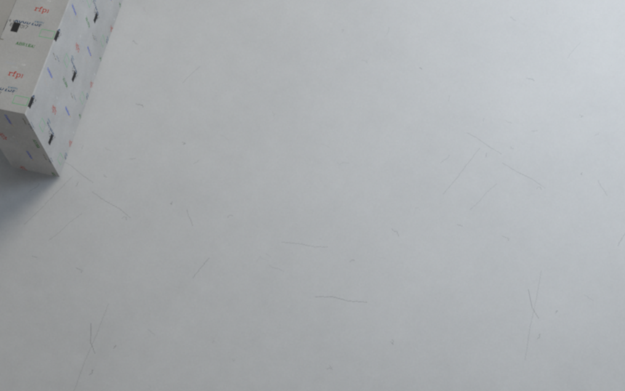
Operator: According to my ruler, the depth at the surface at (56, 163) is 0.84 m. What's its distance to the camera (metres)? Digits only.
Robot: 0.84
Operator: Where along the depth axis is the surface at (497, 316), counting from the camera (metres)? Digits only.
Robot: 0.815
